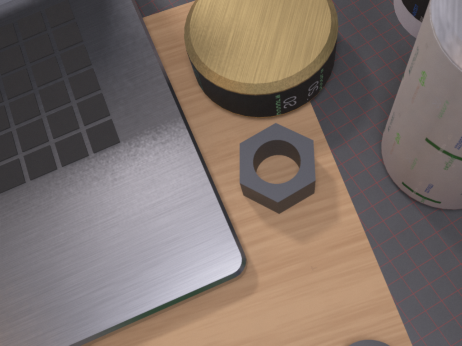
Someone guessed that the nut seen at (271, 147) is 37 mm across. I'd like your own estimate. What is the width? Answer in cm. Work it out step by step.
Distance from the camera: about 26.8 cm
Edges: (239, 168), (314, 168)
Apparent size = 314 - 239 = 75 px
Focal length: about 520 px
Actual size = distance from the camera * apparent size / focal length = 26.8 * 75 / 520 = 3.9 cm
